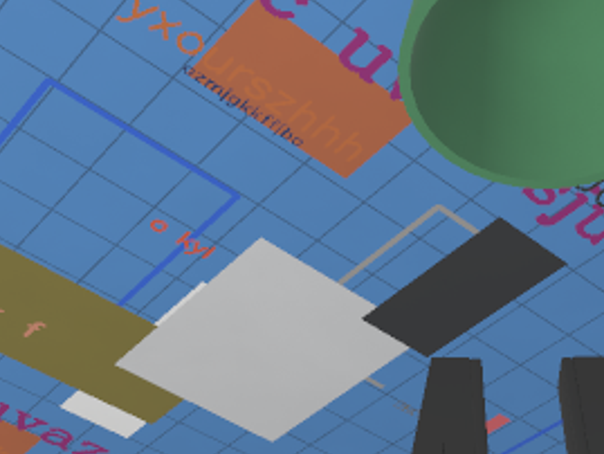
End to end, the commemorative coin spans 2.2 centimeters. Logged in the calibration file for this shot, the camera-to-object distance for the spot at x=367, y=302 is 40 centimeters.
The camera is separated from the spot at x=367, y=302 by 40 centimeters.
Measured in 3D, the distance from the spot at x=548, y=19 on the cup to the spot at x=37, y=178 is 20.7 centimeters.
